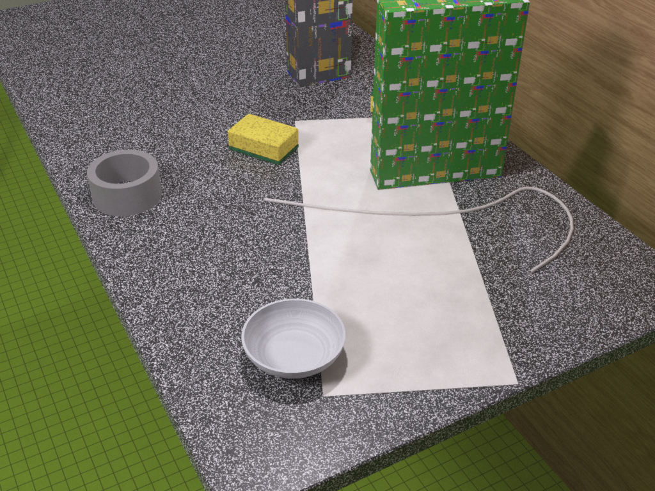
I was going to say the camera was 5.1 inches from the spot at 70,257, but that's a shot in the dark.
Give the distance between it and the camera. That's 95.7 inches.
